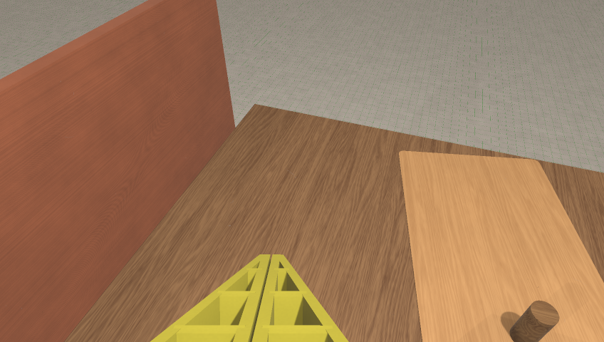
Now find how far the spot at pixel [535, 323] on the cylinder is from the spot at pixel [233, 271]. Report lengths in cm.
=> 32 centimeters.
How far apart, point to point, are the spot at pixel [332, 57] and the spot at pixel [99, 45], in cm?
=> 241.3 centimeters.
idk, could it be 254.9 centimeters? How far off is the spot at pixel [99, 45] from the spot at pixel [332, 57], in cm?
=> 241.3 centimeters.
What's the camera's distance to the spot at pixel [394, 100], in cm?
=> 227.7 centimeters.
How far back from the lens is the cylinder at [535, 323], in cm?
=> 35.5 centimeters.
